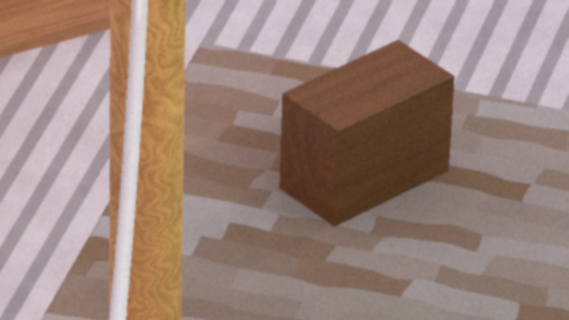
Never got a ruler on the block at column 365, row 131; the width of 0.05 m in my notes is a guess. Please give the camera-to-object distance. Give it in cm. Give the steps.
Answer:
Actual span ≈ 9.1 cm
Edges: (279, 174), (453, 89)
Span in the image = √((453 - 279)² + (174 - 89)²) = 194 px
Focal length ≈ 4220 px
Depth = focal length · actual span / span in the image = 4220 · 9.1 / 194 = 197.9 cm
